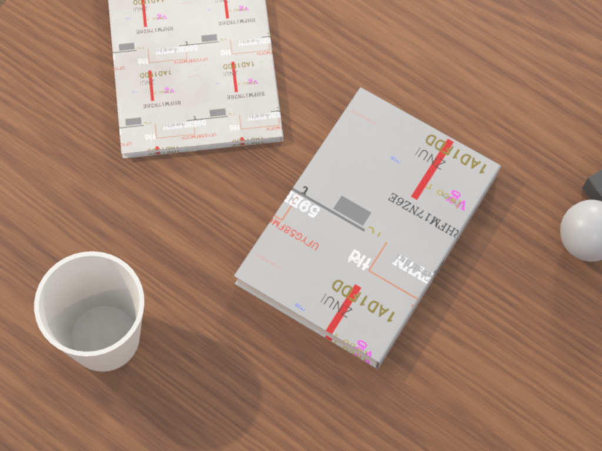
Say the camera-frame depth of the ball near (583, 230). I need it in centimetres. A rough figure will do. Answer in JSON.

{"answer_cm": 103}

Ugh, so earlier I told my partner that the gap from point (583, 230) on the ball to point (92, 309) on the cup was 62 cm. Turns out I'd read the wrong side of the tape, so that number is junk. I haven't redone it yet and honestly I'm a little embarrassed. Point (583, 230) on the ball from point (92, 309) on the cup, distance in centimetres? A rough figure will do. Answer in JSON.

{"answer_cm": 37}

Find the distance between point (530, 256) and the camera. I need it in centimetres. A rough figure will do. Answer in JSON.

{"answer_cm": 107}

